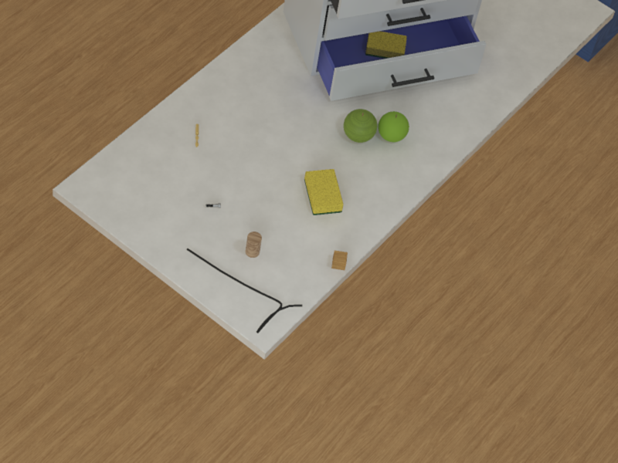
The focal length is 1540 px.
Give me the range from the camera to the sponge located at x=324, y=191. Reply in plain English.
The depth is 365 cm.

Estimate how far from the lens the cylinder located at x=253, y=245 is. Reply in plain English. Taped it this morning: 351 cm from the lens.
That's 351 cm.

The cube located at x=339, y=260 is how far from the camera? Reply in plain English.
That's 354 cm.

